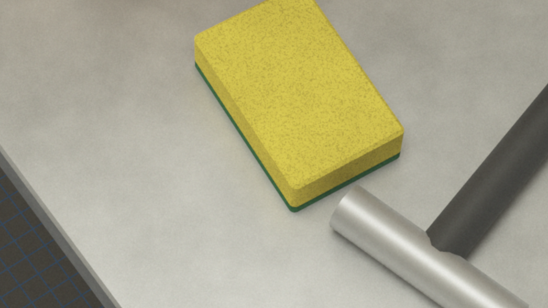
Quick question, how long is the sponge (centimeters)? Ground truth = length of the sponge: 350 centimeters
I think there's been a mix-up: it looks like 11.1 centimeters, not 350 centimeters.
